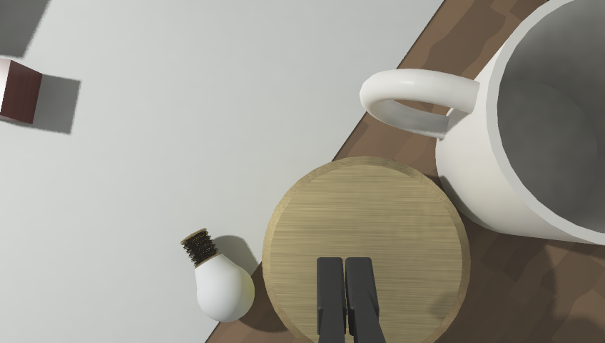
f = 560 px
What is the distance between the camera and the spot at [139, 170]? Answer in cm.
I'd say 27.5 cm.
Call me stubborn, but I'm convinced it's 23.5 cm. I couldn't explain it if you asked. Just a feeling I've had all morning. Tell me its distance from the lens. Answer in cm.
Its depth is about 27.5 cm.
